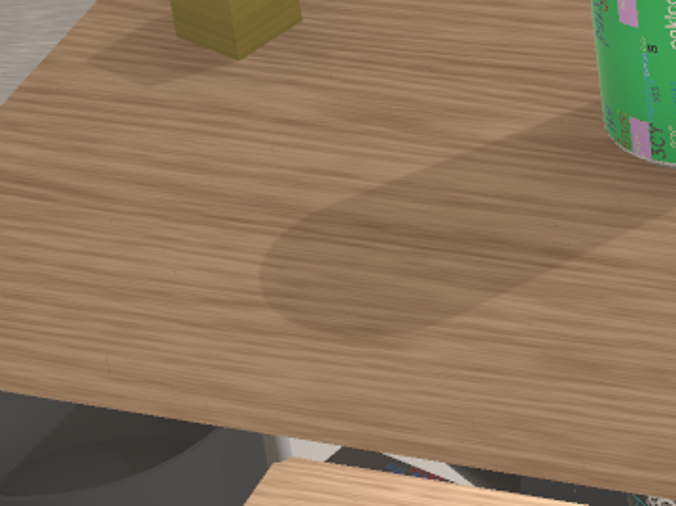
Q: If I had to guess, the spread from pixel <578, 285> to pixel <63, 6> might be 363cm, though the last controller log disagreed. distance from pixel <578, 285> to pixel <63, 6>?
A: 305.4cm
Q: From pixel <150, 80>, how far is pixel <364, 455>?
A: 68.6cm
